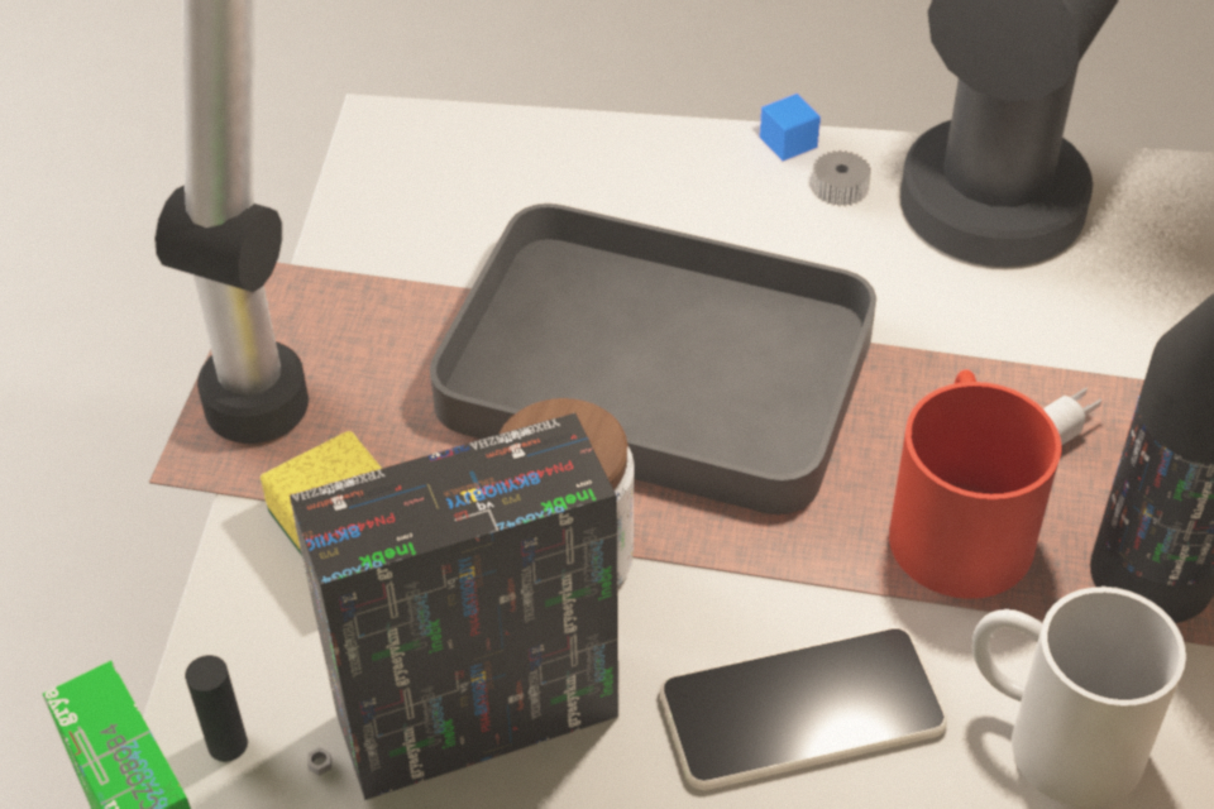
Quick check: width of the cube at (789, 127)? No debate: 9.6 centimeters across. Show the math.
Physical span = 9.6 cm (from the question)
No estimate is needed, so the answer is 9.6 cm.
